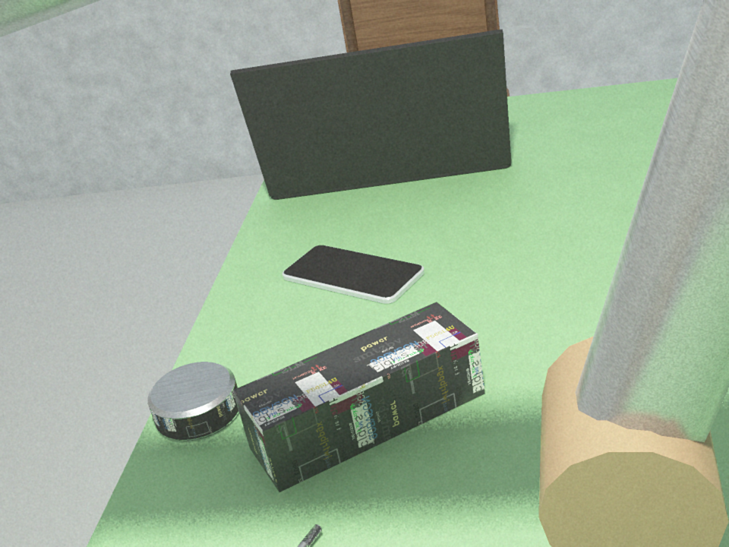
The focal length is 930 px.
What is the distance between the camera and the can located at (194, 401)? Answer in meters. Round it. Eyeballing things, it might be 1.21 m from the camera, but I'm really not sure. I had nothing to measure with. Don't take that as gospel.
0.87 m
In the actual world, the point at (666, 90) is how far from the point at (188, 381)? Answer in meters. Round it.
0.9 m
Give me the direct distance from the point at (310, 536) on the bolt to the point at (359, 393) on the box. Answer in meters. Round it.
0.13 m
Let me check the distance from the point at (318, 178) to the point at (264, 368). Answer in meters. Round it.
0.39 m
